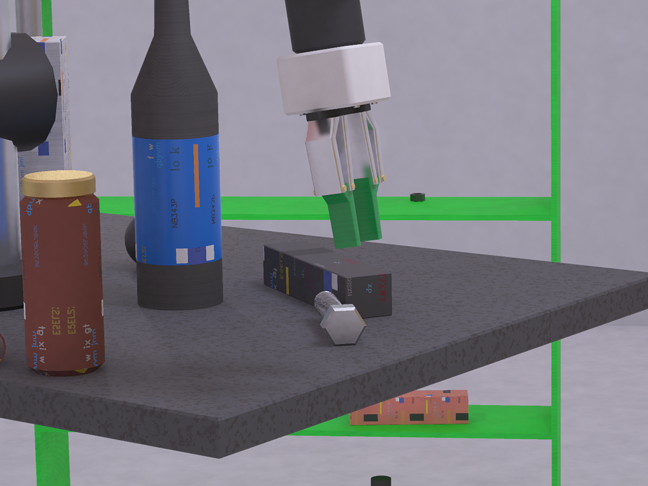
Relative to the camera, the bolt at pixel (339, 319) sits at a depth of 6 ft.
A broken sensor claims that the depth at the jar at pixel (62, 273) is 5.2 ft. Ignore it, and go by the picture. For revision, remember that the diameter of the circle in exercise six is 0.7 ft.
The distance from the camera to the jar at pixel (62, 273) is 5.7 ft.
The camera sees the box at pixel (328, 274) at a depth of 6.4 ft.
